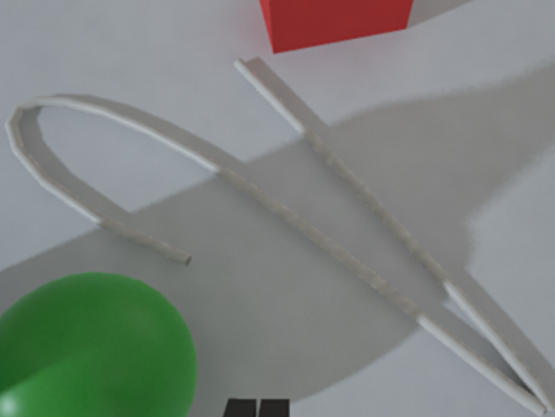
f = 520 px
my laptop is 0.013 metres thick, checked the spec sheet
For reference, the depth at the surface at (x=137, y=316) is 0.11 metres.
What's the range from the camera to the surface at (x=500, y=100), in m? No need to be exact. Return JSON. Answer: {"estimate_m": 0.17}
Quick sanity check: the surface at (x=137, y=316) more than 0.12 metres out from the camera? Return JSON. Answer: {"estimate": false}
